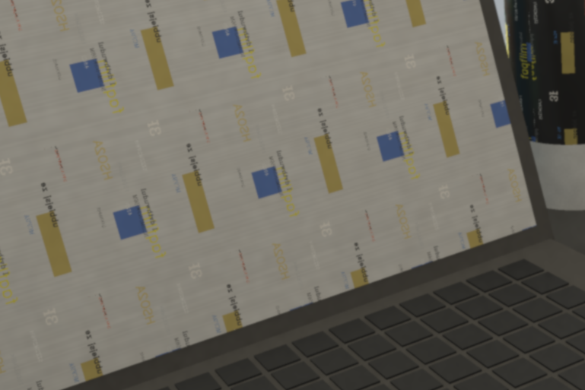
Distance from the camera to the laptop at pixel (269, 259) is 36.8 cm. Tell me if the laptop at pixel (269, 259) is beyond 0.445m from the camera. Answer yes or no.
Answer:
No
